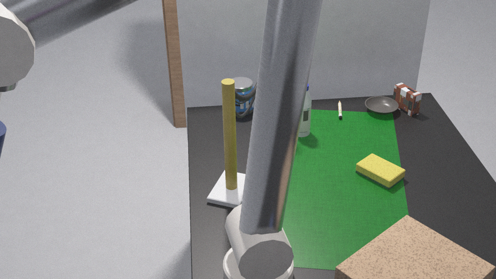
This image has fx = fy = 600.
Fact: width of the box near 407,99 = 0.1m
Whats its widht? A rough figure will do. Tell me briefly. 0.1m wide.
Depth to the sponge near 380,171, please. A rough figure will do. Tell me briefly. That's 1.7m.
